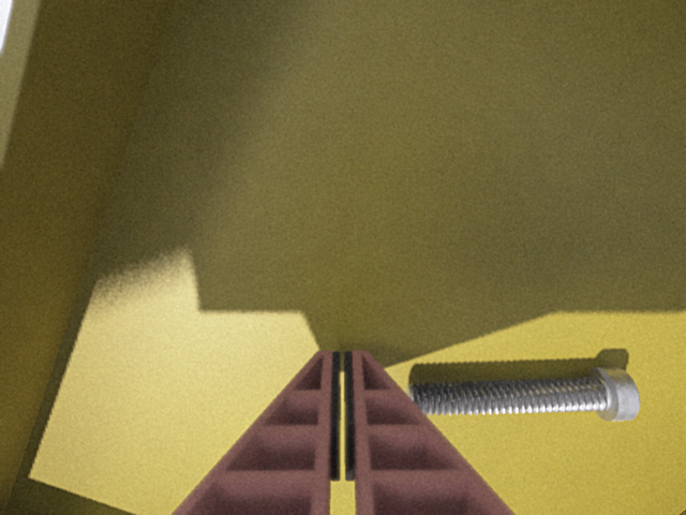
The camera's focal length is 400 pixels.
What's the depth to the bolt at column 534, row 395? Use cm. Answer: 9.4 centimetres
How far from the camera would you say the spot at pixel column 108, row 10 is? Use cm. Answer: 5.7 centimetres
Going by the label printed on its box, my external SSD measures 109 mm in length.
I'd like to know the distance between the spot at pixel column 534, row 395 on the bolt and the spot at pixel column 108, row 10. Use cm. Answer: 11 centimetres
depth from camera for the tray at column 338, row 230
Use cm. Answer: 8.9 centimetres
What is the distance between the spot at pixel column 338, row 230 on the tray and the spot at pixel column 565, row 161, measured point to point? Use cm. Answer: 5 centimetres
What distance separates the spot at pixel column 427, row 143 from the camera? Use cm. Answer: 8.2 centimetres
